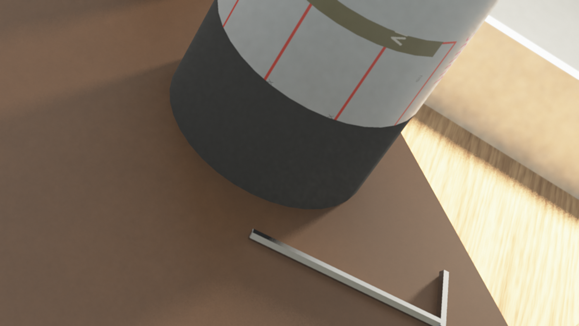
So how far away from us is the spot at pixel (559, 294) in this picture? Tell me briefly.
1.49 metres from the camera.
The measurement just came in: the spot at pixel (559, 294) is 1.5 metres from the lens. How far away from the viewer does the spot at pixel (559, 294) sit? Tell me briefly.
According to the information above, 1.5 metres.
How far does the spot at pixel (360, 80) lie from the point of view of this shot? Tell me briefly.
0.342 metres from the camera.
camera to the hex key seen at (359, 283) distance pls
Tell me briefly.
Depth: 0.363 metres.
